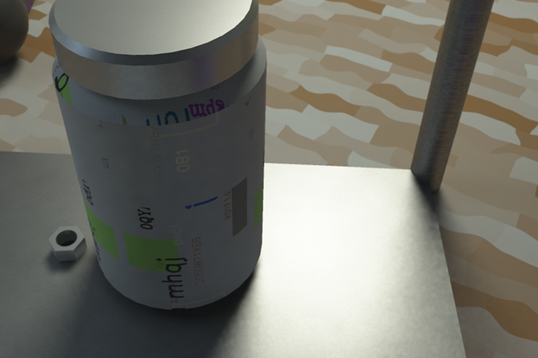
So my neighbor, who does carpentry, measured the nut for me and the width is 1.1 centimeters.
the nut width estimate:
1.1 centimeters.
